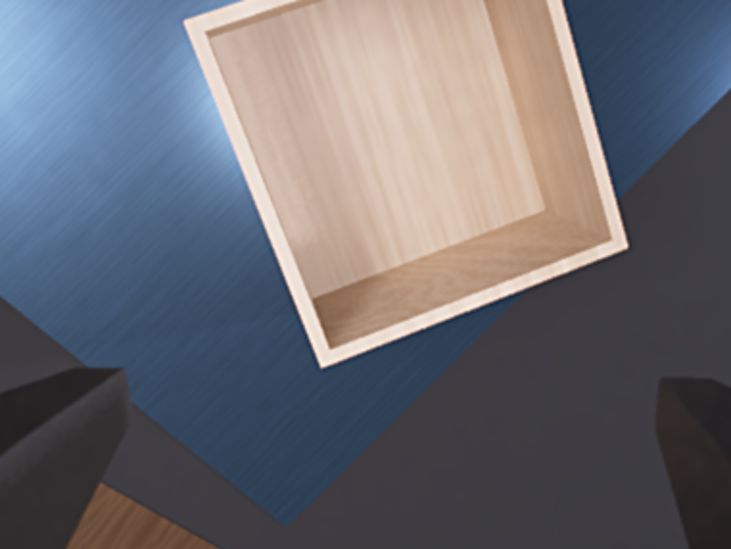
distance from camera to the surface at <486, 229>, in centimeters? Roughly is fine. approx. 45 centimeters
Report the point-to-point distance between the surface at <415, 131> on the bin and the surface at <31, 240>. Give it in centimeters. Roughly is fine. approx. 18 centimeters
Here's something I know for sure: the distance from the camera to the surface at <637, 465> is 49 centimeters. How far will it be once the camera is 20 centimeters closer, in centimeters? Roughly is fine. 29 centimeters
